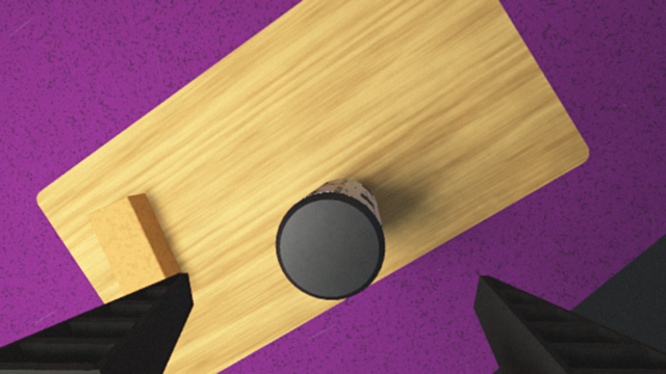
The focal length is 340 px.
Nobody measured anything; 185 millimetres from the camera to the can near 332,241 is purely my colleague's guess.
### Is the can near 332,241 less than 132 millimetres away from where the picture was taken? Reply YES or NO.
NO.

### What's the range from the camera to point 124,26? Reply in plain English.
Point 124,26 sits 321 millimetres from the camera.

